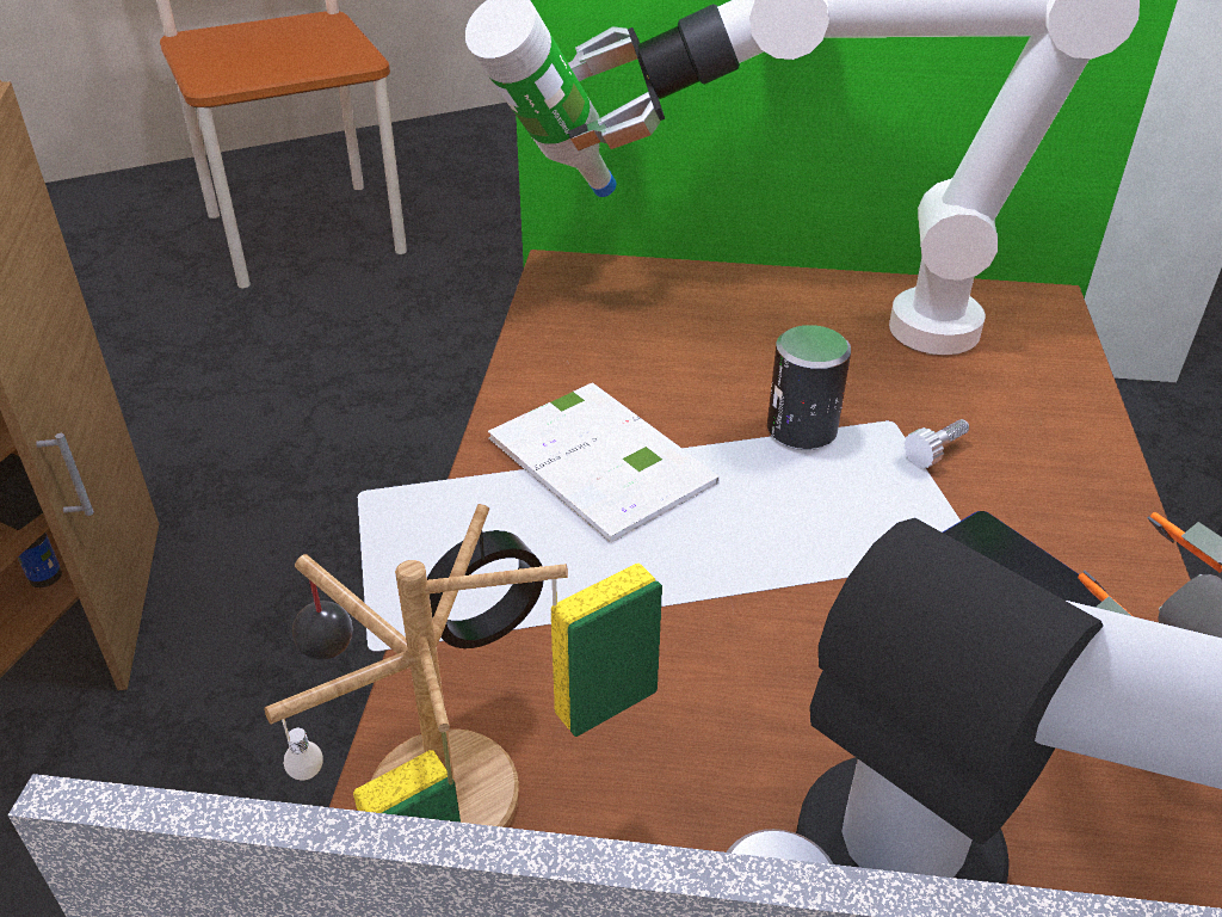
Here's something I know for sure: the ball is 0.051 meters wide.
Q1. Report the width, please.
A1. 0.051 meters

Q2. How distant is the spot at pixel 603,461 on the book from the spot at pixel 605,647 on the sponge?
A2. It comes to 0.537 meters.

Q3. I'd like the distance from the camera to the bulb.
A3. It's 0.905 meters away.

